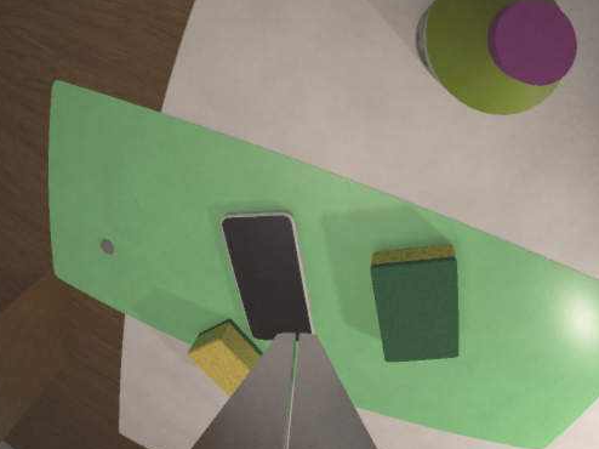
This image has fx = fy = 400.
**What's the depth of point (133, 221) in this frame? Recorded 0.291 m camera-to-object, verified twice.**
0.291 m.

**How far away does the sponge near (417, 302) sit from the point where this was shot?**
0.24 m.

